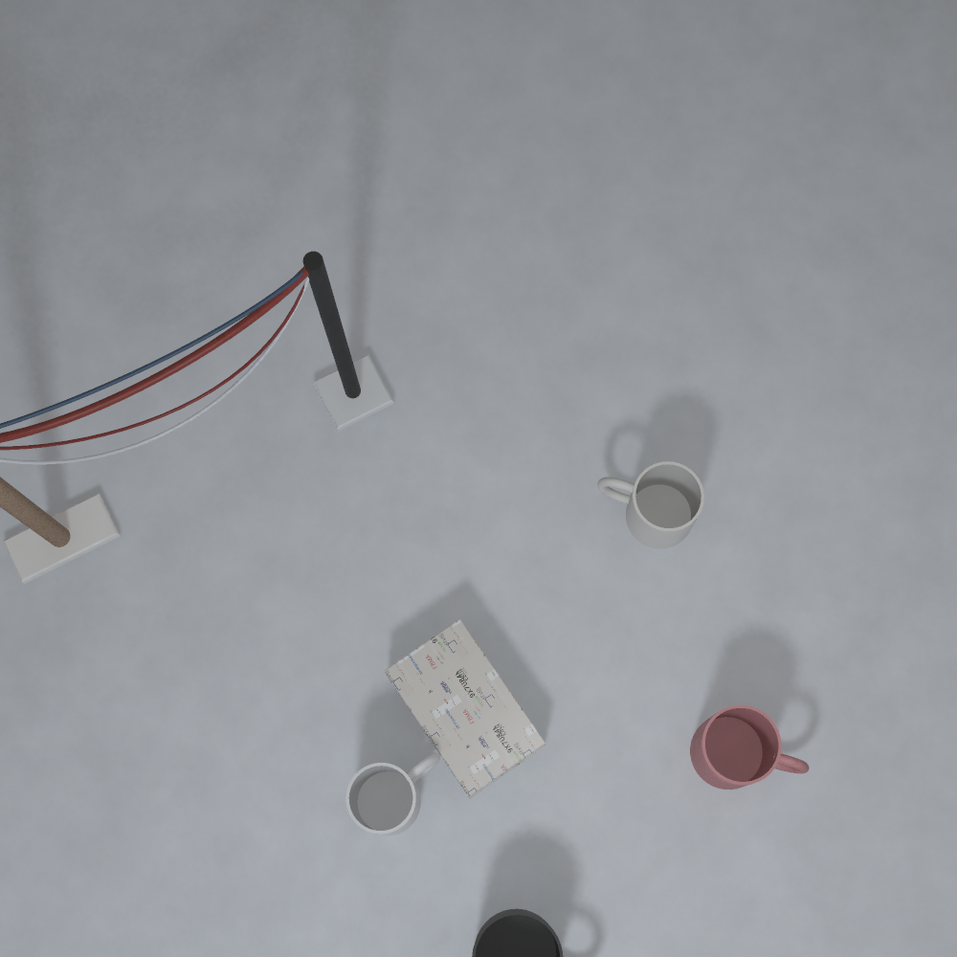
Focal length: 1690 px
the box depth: 1.7 meters
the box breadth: 0.09 meters
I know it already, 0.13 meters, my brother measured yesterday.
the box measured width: 0.13 meters
